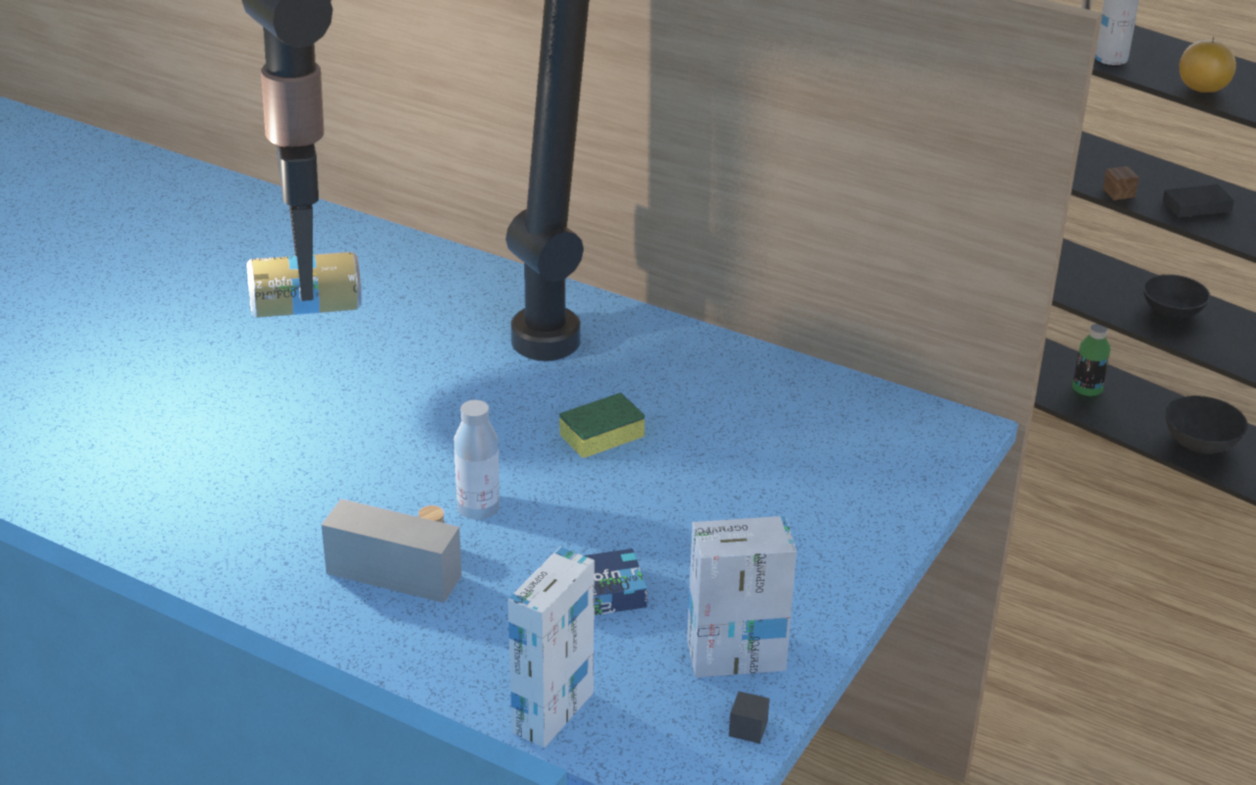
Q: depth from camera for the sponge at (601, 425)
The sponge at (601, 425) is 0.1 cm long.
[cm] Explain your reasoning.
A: 0.1 cm can't be right, so I'll go by the picture.
Physical span ≈ 9.5 cm
Edges: (564, 438), (640, 411)
Span in the image = √((640 − 564)² + (438 − 411)²) = 81 px
Focal length ≈ 1840 px
Distance = focal length × physical span / span in the image = 1840 × 9.5 / 81 = 215.8 cm
